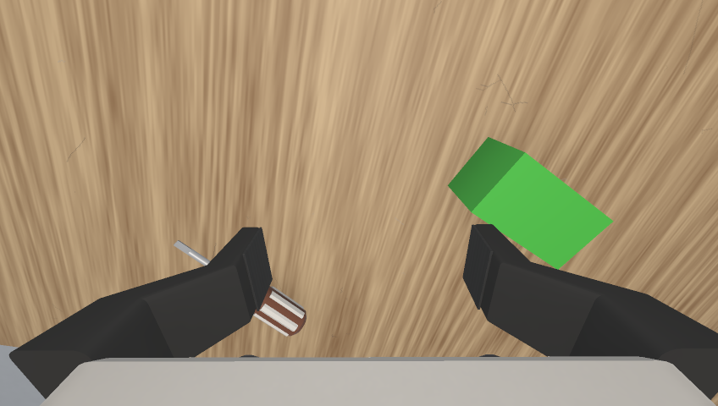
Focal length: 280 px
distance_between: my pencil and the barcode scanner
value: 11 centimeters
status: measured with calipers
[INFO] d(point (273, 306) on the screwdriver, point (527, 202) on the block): 16.8 centimeters
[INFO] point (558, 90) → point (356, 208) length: 13.2 centimeters
